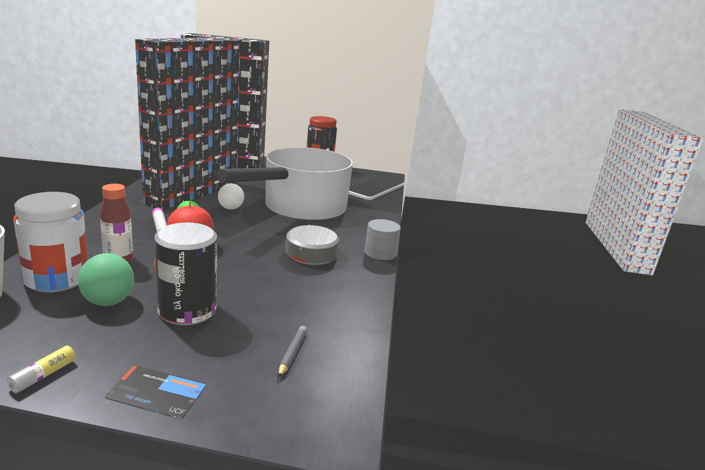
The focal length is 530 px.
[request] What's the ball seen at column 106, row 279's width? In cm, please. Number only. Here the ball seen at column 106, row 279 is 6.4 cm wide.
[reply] 6.4
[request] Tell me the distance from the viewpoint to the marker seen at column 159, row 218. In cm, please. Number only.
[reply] 90.1
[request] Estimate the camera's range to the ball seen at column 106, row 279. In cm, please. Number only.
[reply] 64.3
